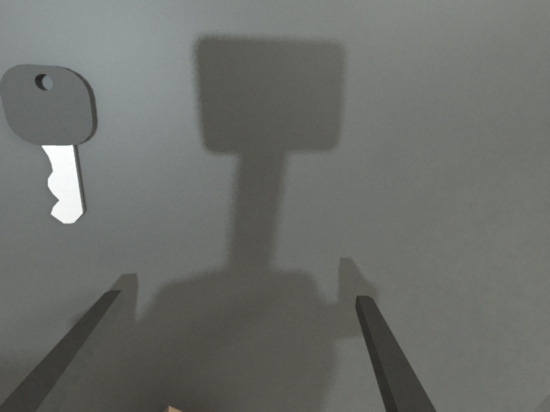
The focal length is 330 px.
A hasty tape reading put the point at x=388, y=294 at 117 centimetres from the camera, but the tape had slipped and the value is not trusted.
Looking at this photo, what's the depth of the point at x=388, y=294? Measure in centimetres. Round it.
14 centimetres
